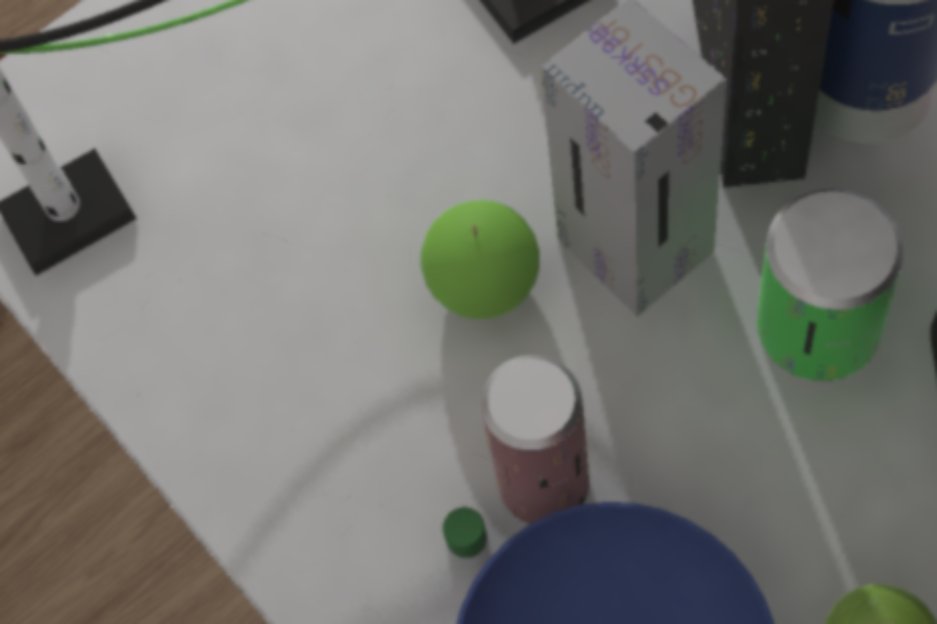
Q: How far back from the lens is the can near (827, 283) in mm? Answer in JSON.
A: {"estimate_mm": 972}
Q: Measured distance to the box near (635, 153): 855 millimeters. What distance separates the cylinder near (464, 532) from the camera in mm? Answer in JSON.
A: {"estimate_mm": 948}
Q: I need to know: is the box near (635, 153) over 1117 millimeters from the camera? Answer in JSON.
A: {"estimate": false}
